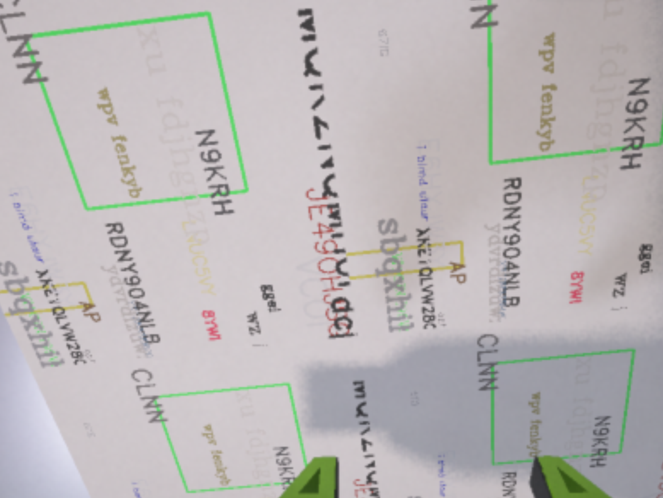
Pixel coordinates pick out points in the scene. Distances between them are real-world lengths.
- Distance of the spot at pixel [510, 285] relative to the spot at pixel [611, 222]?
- roughly 0.031 m
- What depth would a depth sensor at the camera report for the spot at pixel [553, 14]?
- roughly 0.122 m
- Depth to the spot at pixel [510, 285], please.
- roughly 0.151 m
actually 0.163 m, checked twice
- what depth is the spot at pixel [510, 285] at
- 0.163 m
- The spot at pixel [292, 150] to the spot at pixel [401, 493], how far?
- roughly 0.134 m
